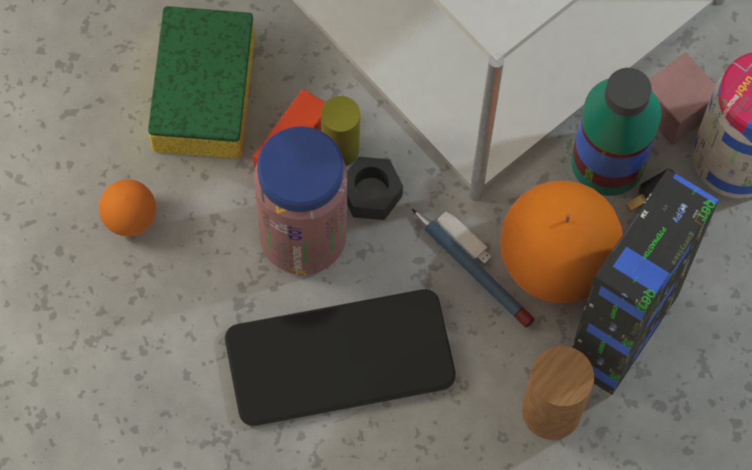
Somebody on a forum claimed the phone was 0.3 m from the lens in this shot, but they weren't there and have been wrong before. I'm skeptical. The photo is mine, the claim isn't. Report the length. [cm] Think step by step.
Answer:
Distance from the camera ≈ 154.3 cm
Endpoints: (232, 377), (447, 336)
Size in the image = √((447 − 232)² + (377 − 336)²) = 219 px
Focal length ≈ 2250 px
Actual size = distance from the camera × size in the image ÷ focal length = 154.3 × 219 ÷ 2250 = 15.0 cm
